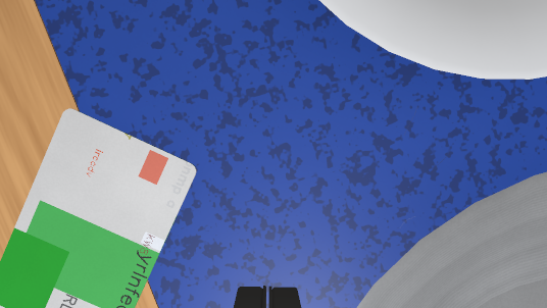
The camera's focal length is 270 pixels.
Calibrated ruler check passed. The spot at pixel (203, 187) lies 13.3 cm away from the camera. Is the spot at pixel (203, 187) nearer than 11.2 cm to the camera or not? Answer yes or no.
no

